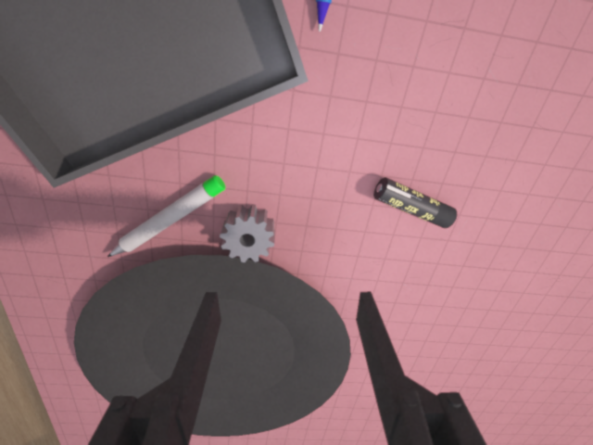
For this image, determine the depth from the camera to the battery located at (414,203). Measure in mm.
226
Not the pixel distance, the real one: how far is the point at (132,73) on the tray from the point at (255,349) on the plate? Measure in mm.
263
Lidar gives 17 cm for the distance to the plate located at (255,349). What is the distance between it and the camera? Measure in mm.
170
